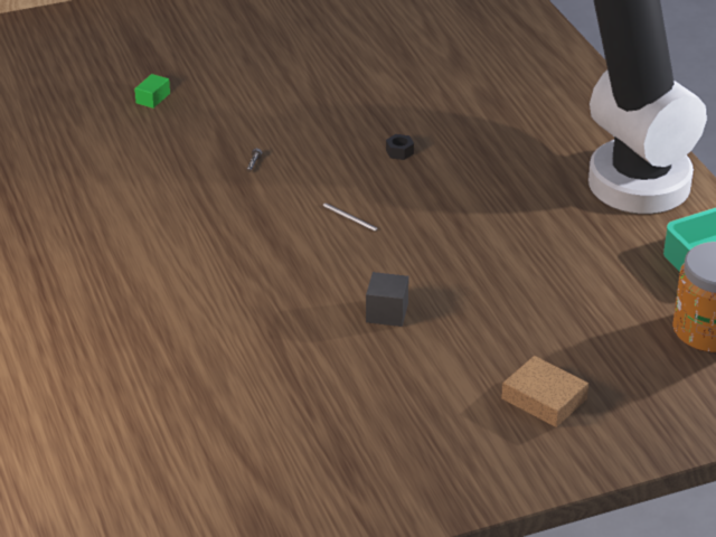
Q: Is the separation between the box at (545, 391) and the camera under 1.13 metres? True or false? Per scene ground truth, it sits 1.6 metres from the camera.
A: false
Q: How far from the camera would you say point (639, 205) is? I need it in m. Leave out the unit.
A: 1.83
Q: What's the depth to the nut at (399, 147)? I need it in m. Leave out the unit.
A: 1.91
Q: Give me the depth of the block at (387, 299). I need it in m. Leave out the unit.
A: 1.68
